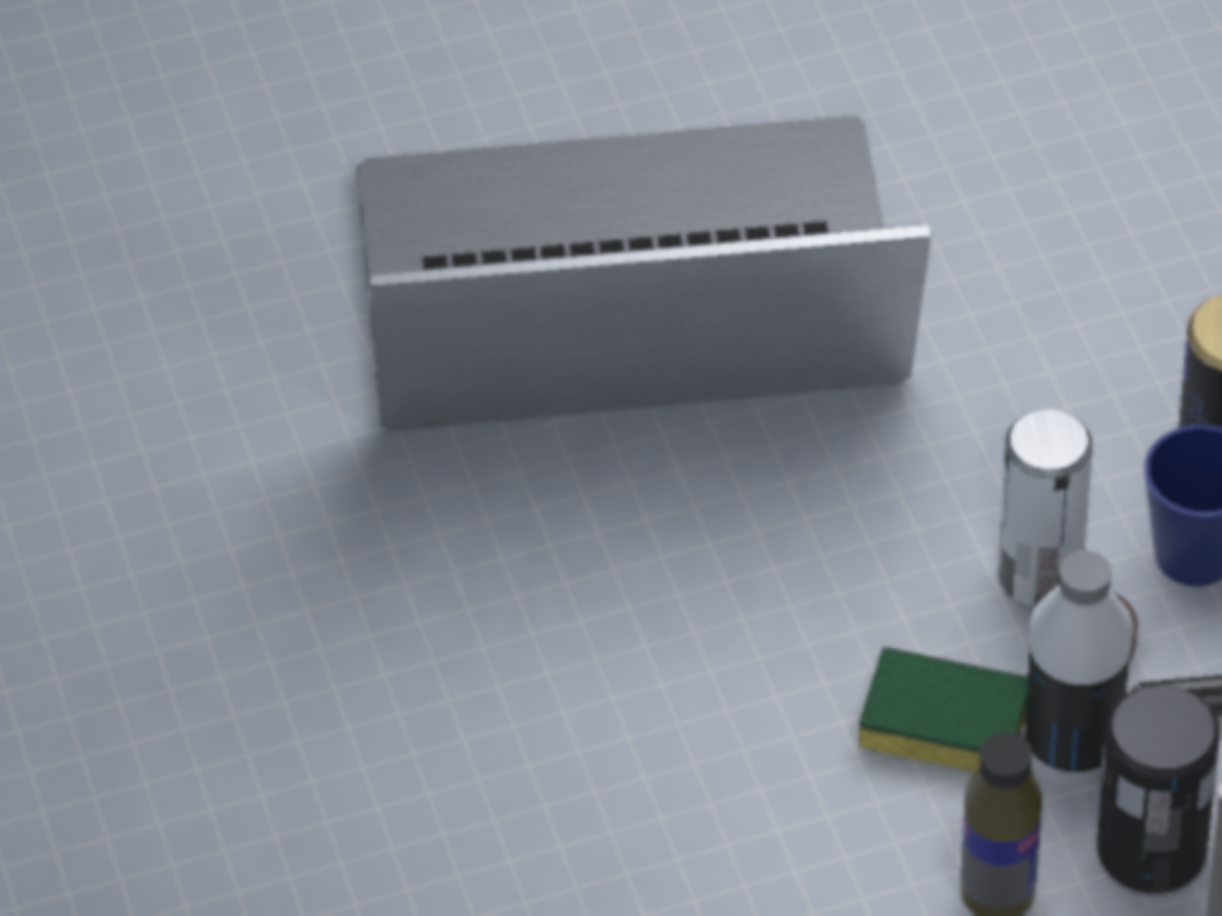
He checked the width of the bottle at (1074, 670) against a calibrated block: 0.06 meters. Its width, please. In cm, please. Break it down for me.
True span = 6.0 cm (given)
Answer: 6.0 cm
